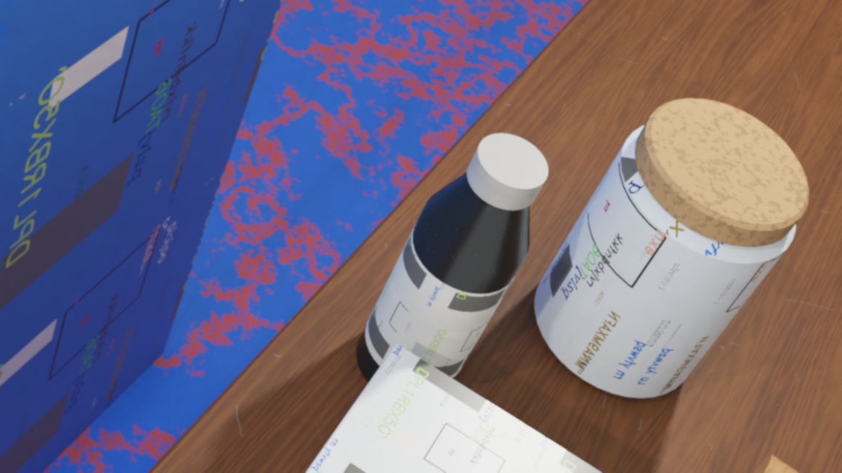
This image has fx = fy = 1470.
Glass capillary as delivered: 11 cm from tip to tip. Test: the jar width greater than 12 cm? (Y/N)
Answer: N
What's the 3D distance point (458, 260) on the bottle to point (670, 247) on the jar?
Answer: ~10 cm
